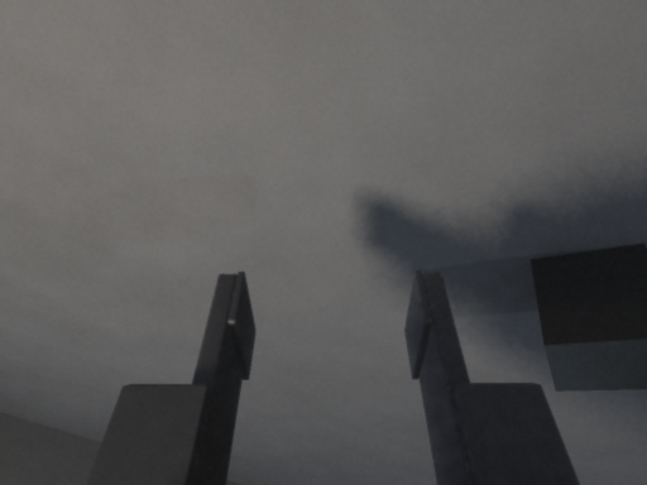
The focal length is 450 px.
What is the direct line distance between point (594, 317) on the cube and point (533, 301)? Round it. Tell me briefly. About 4 cm apart.
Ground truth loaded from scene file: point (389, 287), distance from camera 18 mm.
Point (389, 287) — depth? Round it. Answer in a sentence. That 18 mm doesn't fit this picture. I'd estimate 18 cm.
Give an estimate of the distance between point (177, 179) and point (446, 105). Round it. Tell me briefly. Around 9 cm, point to point.
